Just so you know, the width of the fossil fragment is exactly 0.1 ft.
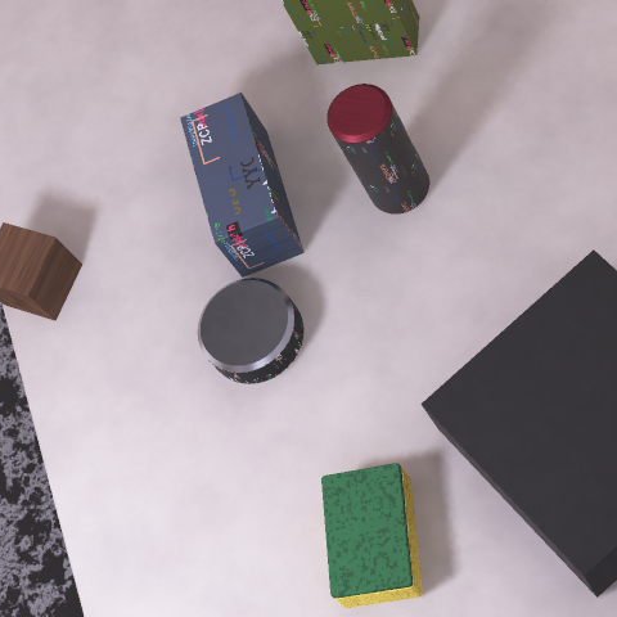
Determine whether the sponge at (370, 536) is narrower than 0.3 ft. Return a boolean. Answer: True
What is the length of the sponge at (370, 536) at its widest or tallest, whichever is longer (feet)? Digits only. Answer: 0.3
